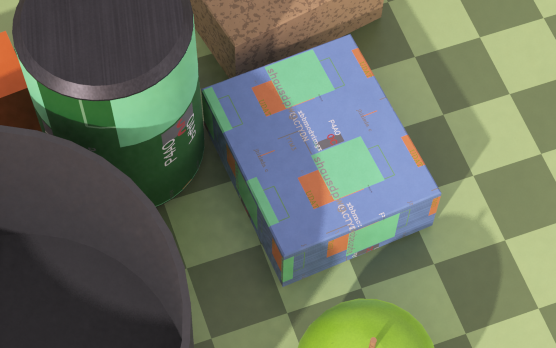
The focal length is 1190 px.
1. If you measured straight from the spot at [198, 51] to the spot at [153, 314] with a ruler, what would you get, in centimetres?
14.6
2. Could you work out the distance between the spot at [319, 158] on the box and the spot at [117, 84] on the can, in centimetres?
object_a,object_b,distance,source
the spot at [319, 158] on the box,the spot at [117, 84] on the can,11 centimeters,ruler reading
11
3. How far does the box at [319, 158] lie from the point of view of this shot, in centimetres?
53.3
